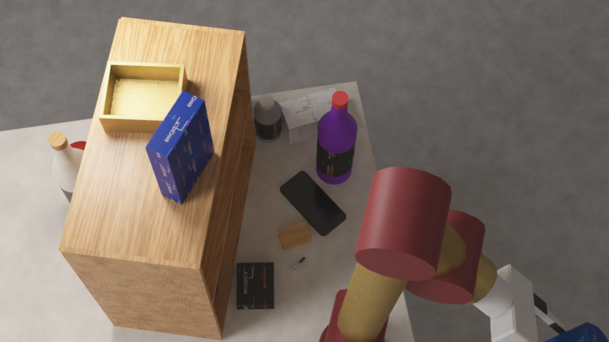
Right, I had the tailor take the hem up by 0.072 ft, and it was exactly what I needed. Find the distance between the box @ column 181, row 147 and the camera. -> 4.1 ft
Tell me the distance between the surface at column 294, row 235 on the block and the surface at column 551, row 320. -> 1.9 ft
